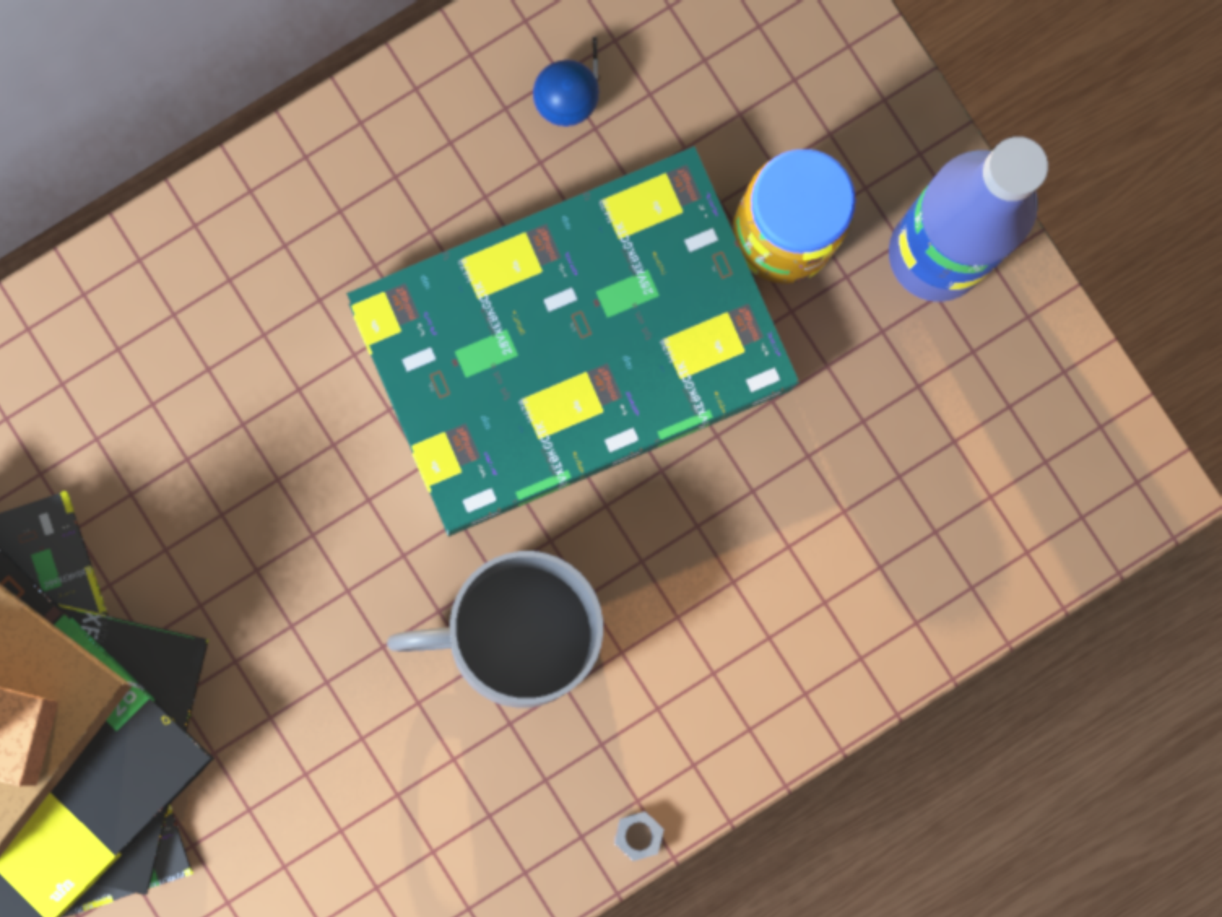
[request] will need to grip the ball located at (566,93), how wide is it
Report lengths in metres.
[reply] 0.04
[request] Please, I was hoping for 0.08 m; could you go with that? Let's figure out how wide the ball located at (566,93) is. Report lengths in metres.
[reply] 0.04
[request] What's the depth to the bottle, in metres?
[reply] 1.47
